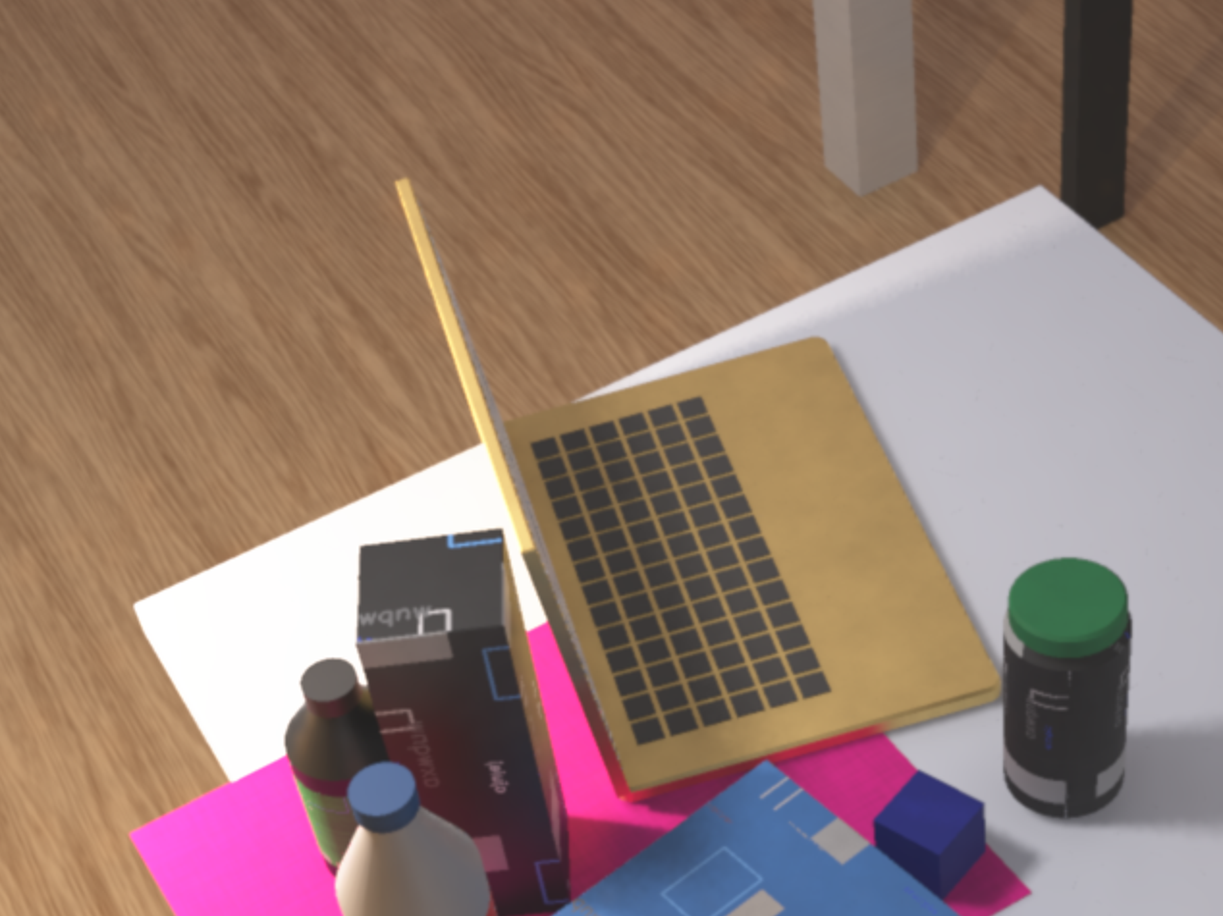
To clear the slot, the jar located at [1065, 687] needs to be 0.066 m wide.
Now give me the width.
0.059 m, roughly.

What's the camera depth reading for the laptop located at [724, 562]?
Somewhere near 1.377 m.

